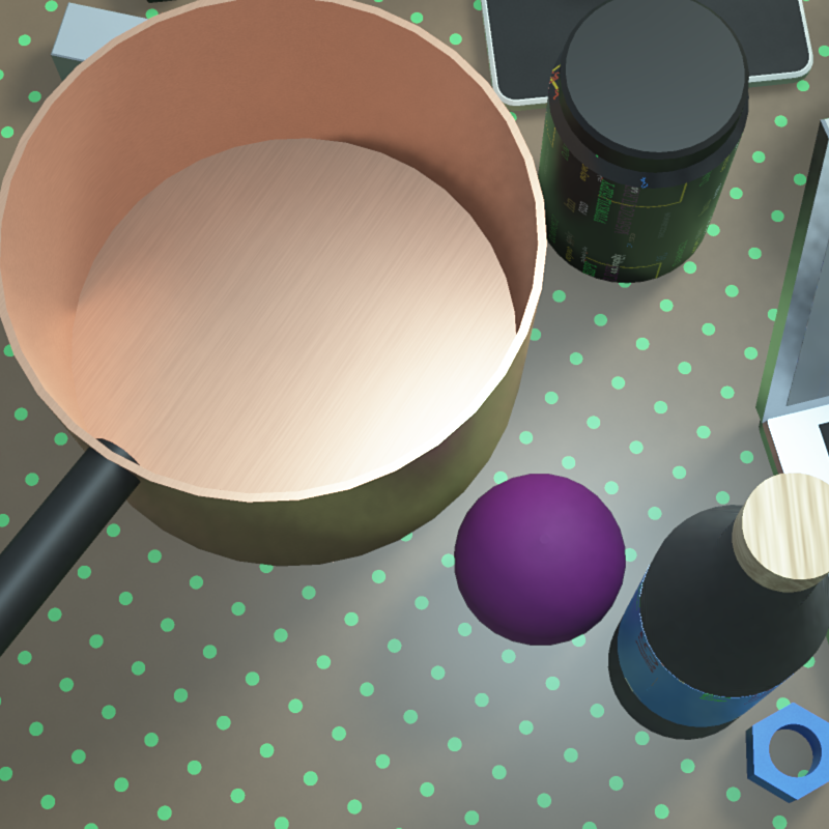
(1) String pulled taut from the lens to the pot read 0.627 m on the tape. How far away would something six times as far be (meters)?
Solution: 3.762 m
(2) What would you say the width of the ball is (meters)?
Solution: ~0.056 m
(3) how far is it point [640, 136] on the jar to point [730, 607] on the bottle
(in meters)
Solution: ~0.167 m
